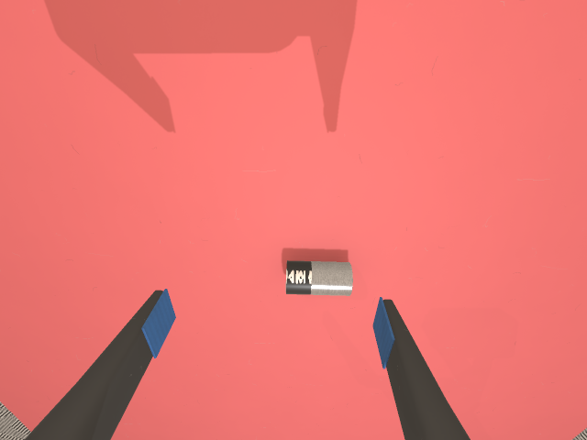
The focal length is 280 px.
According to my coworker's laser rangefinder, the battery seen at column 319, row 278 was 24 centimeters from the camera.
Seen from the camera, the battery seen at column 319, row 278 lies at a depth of 24 centimeters.
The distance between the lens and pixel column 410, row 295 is 28.7 centimeters.
